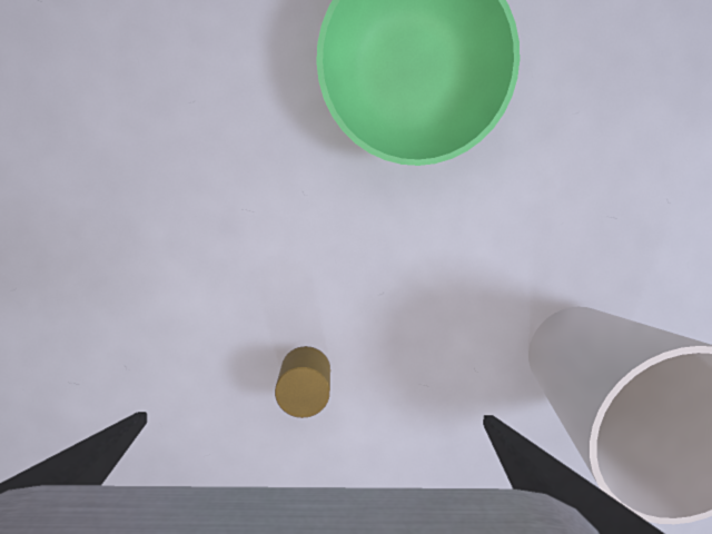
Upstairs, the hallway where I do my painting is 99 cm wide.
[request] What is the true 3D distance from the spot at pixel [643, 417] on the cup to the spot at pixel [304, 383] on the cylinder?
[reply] 18.7 cm
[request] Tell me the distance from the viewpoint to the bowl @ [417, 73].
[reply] 26.1 cm
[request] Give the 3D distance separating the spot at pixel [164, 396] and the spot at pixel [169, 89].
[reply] 17.9 cm
